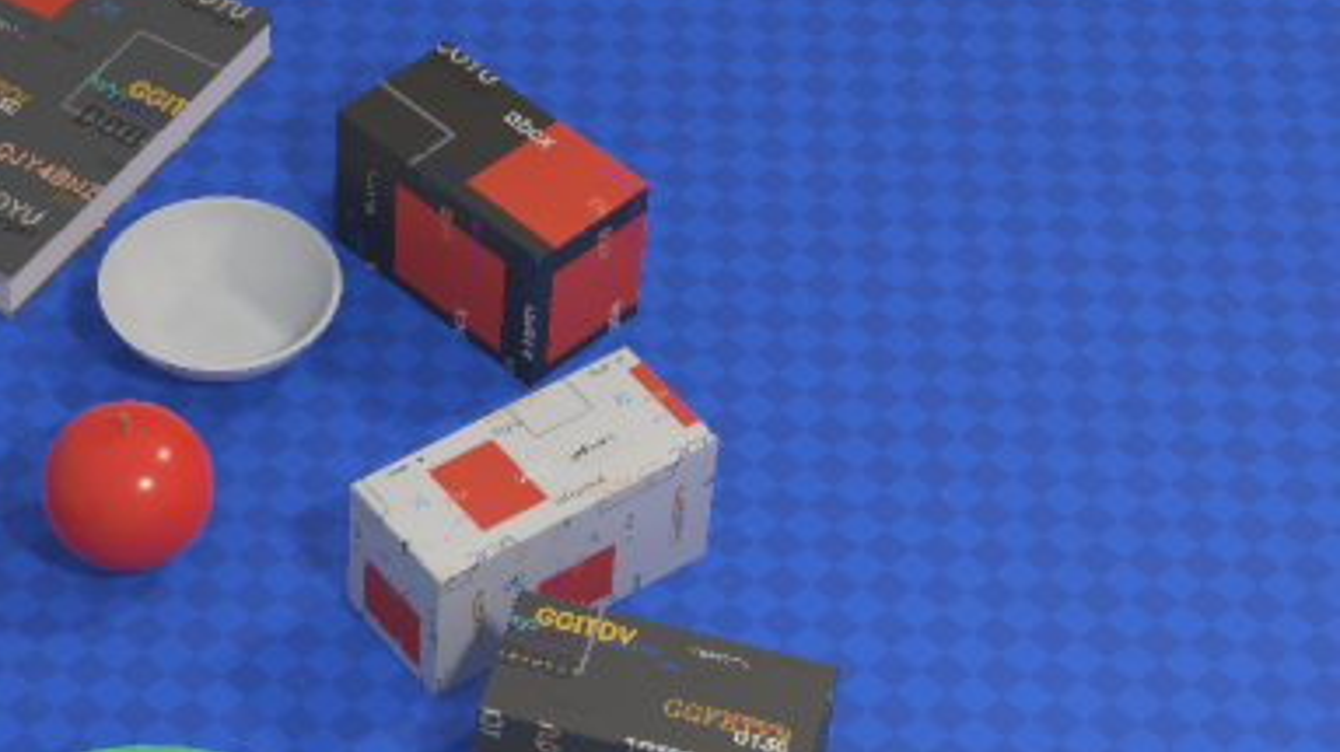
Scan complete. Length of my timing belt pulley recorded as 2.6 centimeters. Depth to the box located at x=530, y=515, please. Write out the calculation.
Actual span: about 15.3 cm
Endpoints: (359, 608), (703, 426)
Span in the image = sqrt((703 - 359)^2 + (608 - 426)^2) = 389 px
Focal length: about 3920 px
Distance from the camera = focal length * actual span / span in the image = 3920 * 15.3 / 389 = 154.2 cm
